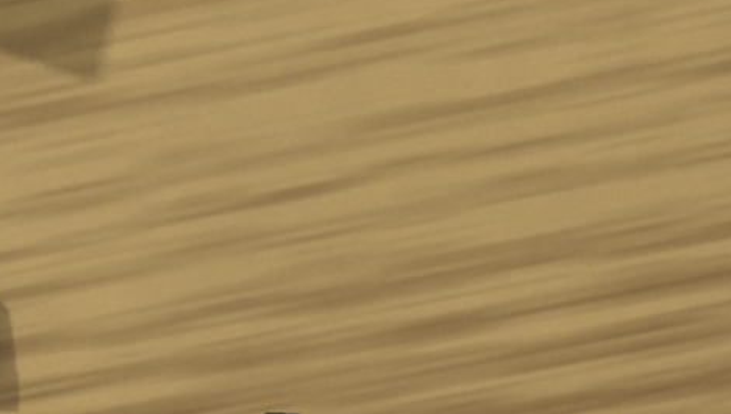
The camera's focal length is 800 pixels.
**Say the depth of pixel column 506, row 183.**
~8 in

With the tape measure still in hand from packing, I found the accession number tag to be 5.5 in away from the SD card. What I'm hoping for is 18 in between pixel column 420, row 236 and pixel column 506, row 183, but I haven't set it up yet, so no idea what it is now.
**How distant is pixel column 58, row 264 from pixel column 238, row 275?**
~1.8 in

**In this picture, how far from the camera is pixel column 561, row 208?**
~8.1 in

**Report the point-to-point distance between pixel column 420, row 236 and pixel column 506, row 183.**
~1 in

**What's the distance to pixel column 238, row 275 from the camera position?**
~8.5 in

